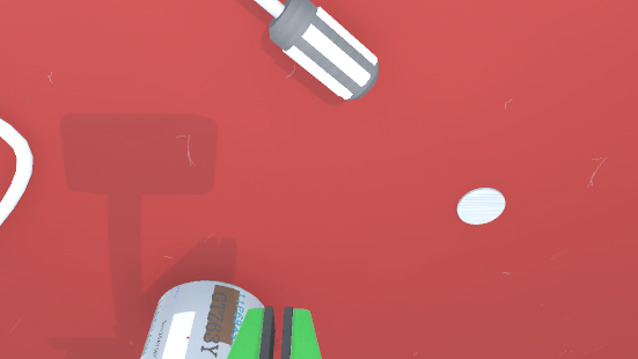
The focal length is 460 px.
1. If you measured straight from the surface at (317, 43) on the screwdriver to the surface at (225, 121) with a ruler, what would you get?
About 6.7 centimetres.
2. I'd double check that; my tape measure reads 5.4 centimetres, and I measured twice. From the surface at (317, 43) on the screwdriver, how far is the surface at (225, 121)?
5.4 centimetres.
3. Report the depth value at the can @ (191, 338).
About 20.2 centimetres.
